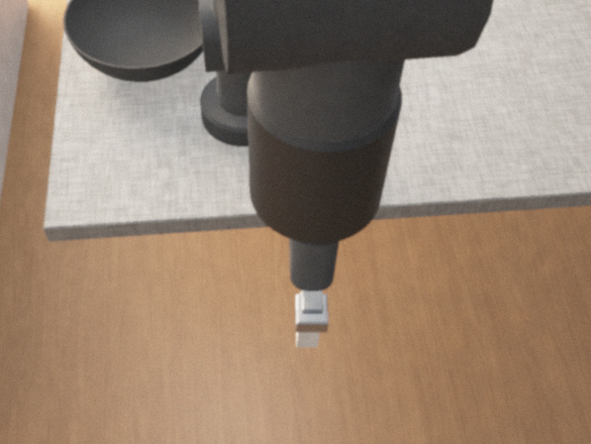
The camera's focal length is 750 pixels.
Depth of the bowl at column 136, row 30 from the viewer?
around 1.045 metres
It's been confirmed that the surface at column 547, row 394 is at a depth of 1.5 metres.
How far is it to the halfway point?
0.75 metres
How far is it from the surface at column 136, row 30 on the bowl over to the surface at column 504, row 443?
around 1.018 metres
